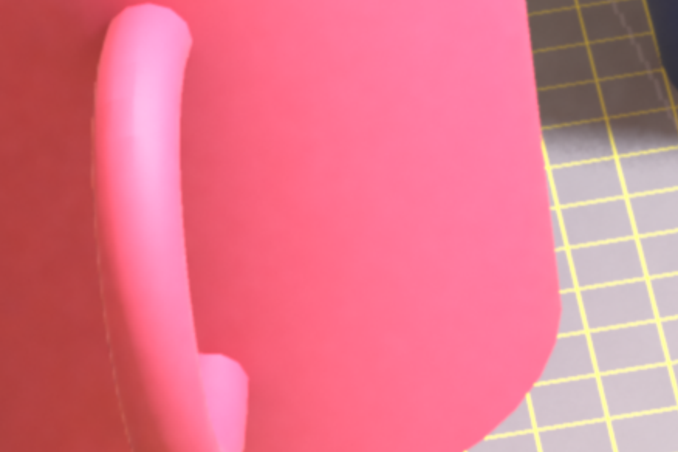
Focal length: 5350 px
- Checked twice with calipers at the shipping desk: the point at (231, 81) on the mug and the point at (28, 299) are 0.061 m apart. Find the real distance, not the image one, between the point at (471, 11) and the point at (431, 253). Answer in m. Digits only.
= 0.041
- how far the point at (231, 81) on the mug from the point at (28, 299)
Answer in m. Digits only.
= 0.061
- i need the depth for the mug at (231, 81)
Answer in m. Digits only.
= 0.84
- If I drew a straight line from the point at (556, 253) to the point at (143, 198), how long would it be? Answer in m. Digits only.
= 0.154
